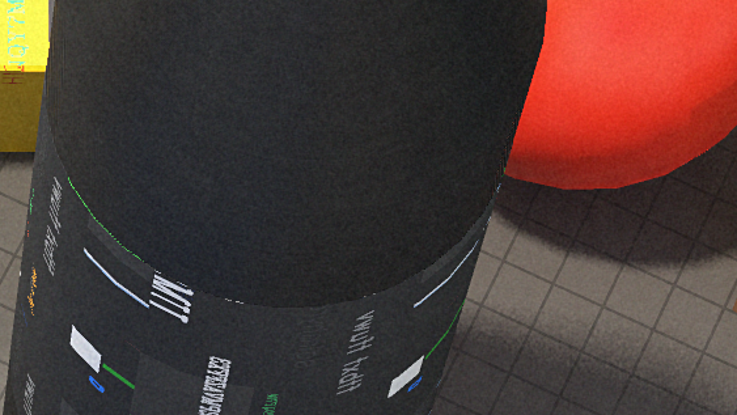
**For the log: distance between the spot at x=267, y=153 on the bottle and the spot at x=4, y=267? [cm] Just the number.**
21

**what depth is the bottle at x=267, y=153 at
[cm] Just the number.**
81.5

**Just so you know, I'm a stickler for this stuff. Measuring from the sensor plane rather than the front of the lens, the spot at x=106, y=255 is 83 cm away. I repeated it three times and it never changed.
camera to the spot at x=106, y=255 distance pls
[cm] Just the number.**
83

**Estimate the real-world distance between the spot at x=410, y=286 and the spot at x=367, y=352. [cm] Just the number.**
2.1

